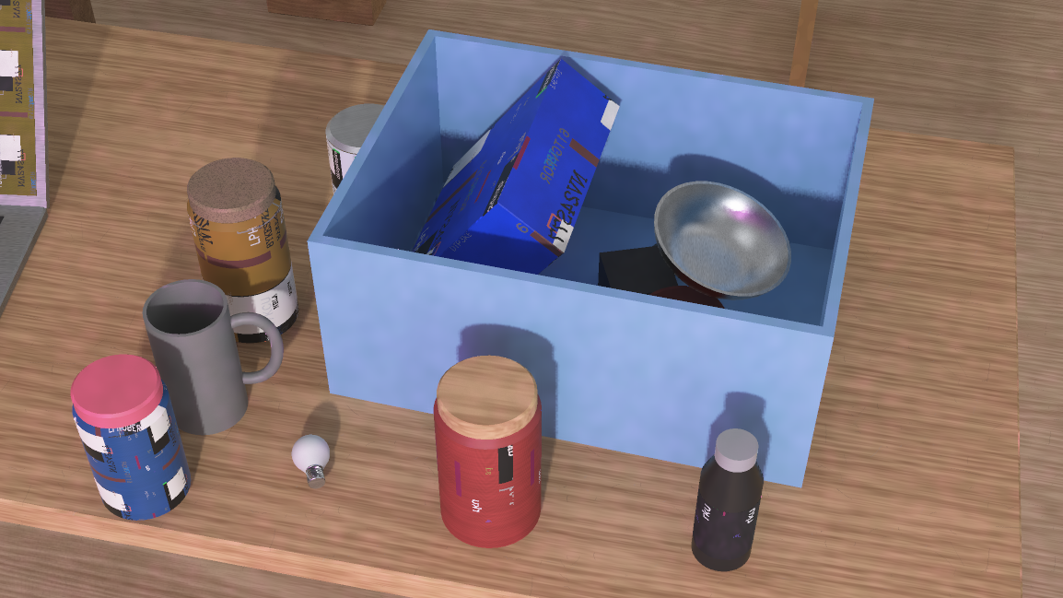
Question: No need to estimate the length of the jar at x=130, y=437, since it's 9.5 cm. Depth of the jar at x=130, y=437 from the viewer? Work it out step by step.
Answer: Actual size = 9.5 cm, as given
Opposite edges: (105, 357), (158, 516)
Size in the image = sqrt((158 - 105)**2 + (516 - 357)**2) = 168 px
Focal length ~ 1430 px
Depth = focal length * actual size / size in the image = 1430 * 9.5 / 168 = 80.9 cm
